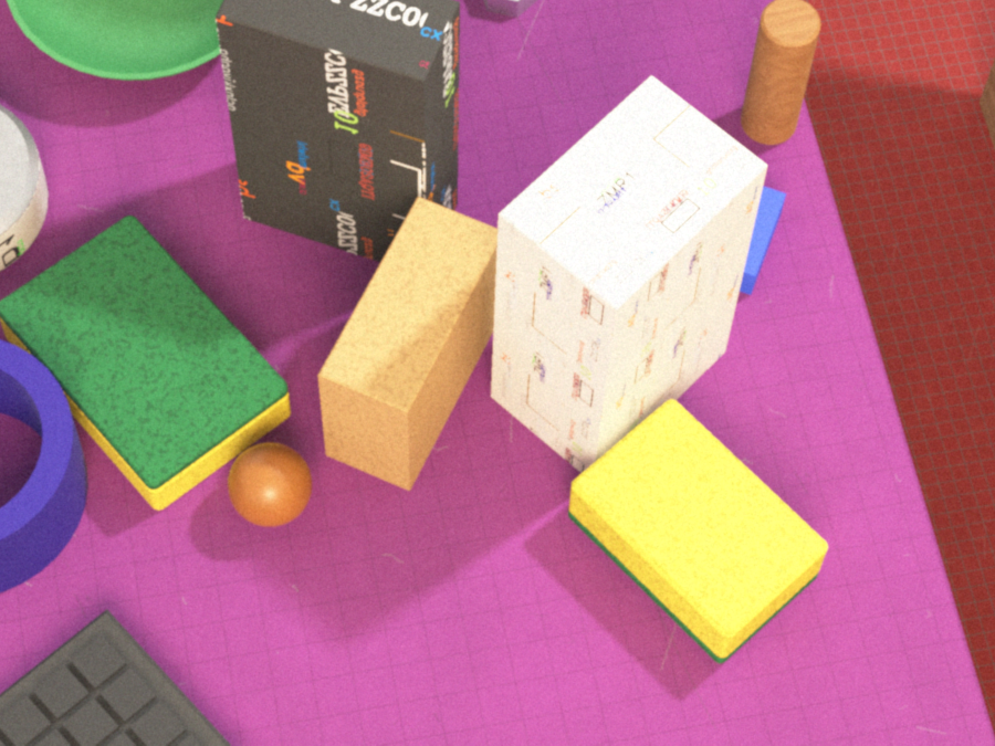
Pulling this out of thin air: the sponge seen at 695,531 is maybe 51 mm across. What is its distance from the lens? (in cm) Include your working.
Actual size ≈ 6.7 cm
Endpoints: (639, 585), (751, 472)
Size in pixels = √((751 − 639)² + (585 − 472)²) = 159 px
Focal length ≈ 2380 px
Depth = focal length × actual size / size in pixels = 2380 × 6.7 / 159 = 100.3 cm
